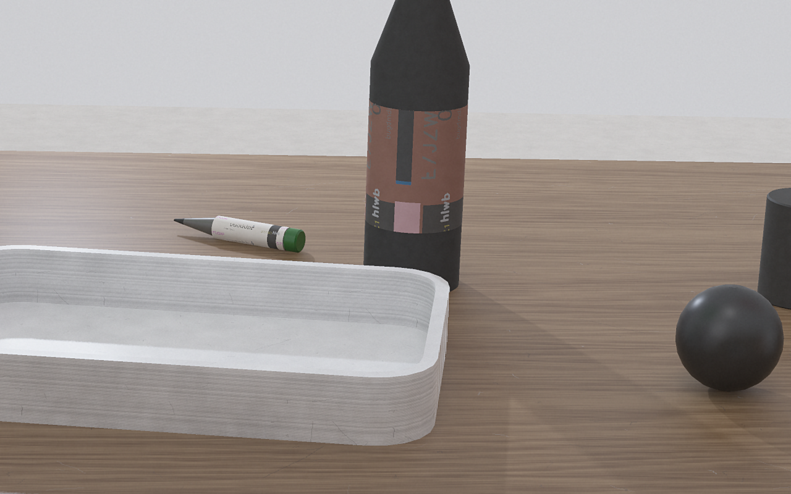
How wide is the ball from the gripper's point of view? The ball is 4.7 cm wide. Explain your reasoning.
True span = 4.7 cm (from the question)
No estimate is needed, so the answer is 4.7 cm.
